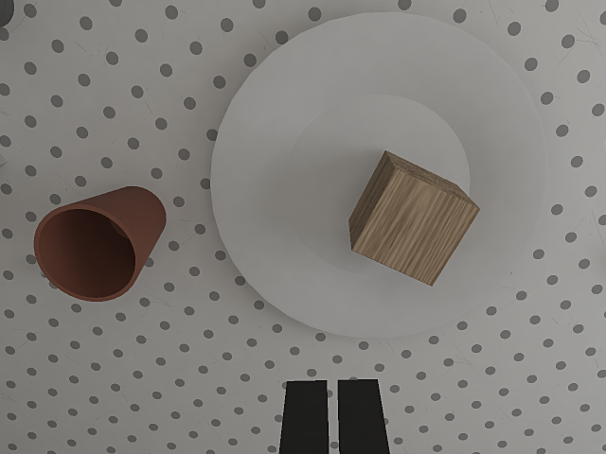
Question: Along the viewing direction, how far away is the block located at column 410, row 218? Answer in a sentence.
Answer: The distance between the lens and the block located at column 410, row 218 is 28.6 centimeters.

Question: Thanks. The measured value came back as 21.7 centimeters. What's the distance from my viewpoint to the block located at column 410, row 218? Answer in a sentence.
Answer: The distance from the camera to the block located at column 410, row 218 is 21.7 centimeters.

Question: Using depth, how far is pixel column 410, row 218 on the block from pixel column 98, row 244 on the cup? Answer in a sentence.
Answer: Pixel column 410, row 218 on the block and pixel column 98, row 244 on the cup are 17 centimeters apart.

